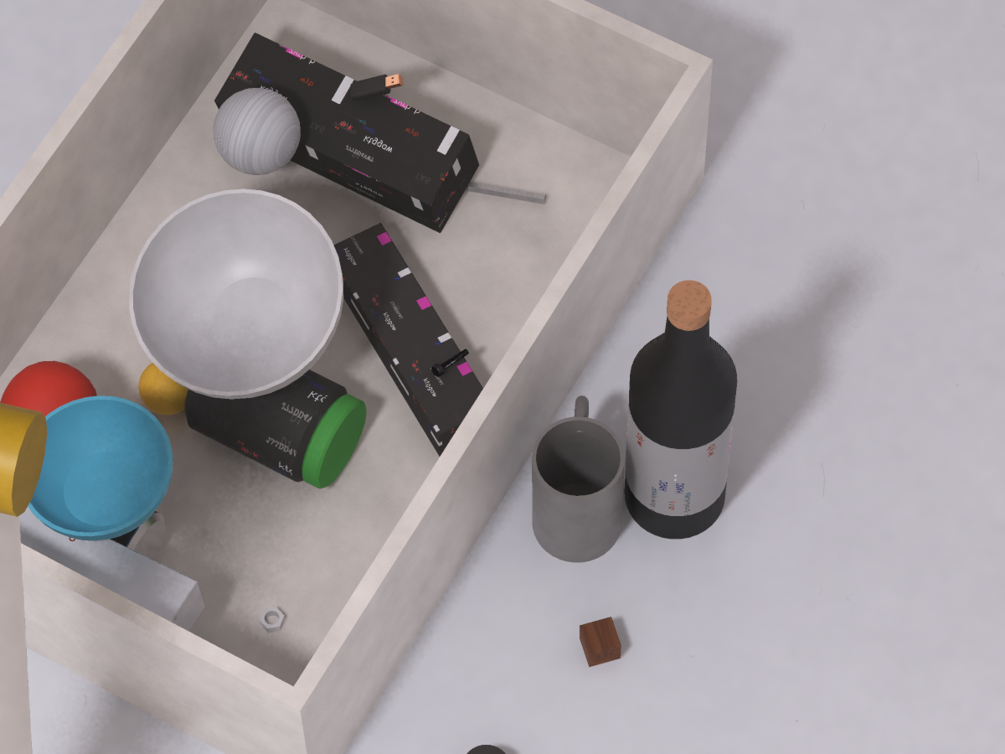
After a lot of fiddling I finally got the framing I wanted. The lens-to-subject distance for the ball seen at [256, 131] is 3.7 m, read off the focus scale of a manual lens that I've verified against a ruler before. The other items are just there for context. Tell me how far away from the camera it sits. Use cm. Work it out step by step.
Depth ≈ 370.0 cm (given)
No estimate is needed, so the answer is 370.0 cm.
